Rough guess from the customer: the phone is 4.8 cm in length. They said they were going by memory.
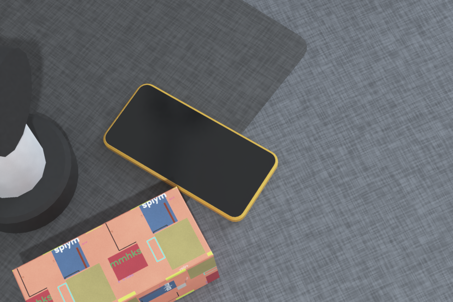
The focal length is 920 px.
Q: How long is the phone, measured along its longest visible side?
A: 14.2 cm.
